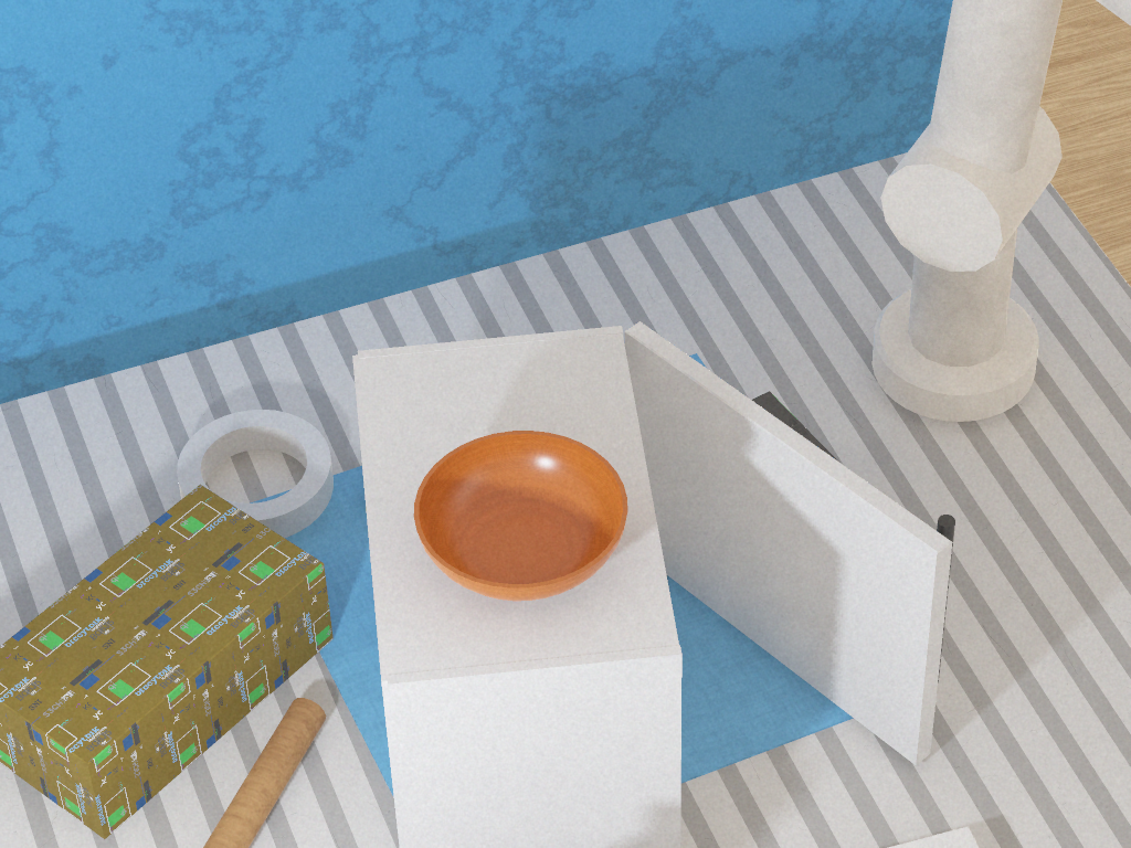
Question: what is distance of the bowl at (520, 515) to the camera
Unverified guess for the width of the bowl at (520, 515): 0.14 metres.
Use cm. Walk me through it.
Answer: Physical size ≈ 12.7 cm
Edges: (414, 515), (626, 515)
Apparent size = 626 - 414 = 212 px
Focal length ≈ 2940 px
Distance = focal length * physical size / apparent size = 2940 * 12.7 / 212 = 176.1 cm
